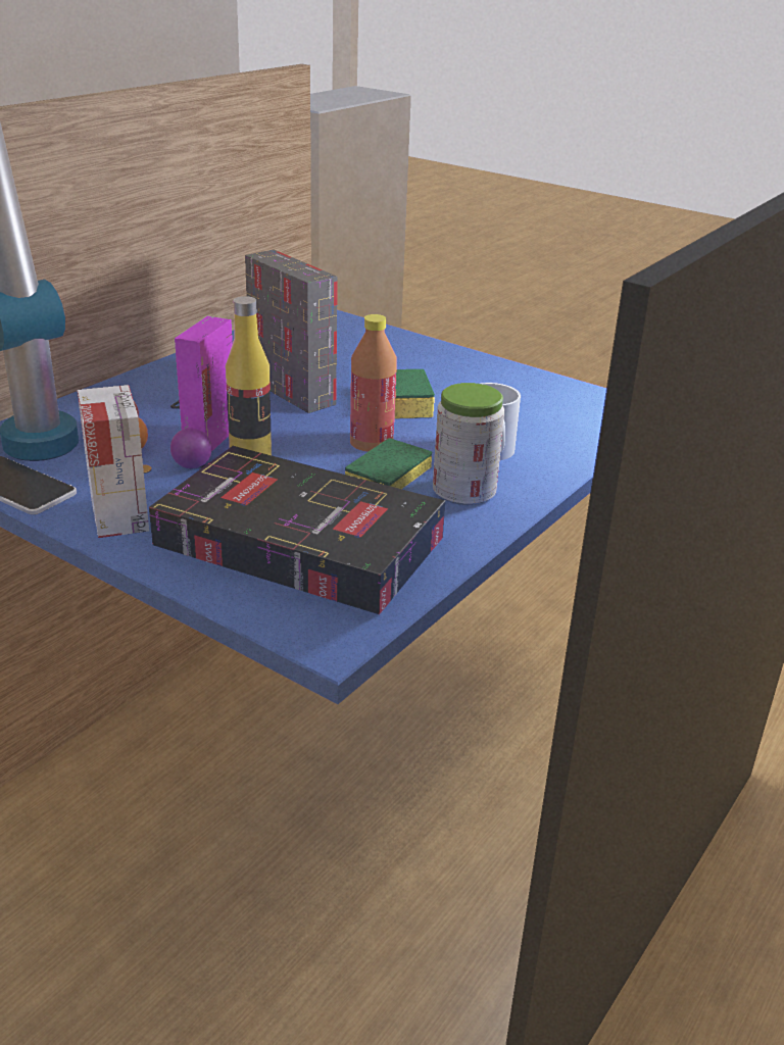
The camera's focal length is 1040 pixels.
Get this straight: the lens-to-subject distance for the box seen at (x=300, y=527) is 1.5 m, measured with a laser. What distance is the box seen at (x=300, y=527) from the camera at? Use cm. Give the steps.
Distance from the camera = 150.0 cm (from the question)
There's nothing to calculate: the depth is 150.0 cm.
